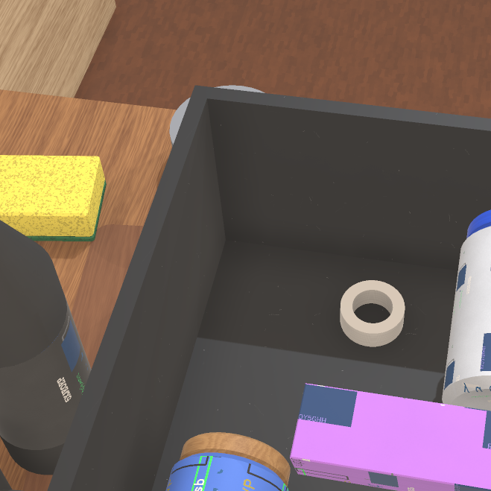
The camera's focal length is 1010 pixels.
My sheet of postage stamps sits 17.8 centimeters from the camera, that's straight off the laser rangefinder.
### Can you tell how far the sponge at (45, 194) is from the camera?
~85.5 centimeters.

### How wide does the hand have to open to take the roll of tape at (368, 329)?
~5 centimeters.

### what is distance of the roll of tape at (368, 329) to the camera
~78.2 centimeters.

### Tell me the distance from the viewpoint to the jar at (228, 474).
~64 centimeters.

